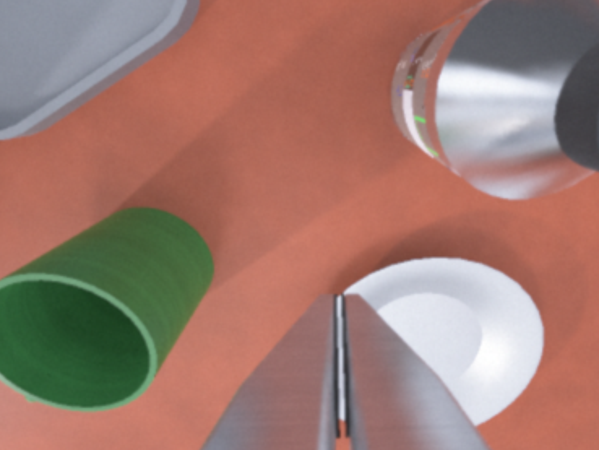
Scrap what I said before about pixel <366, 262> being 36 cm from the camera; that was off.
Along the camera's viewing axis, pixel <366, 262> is 22.9 cm out.
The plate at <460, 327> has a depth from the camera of 23.9 cm.
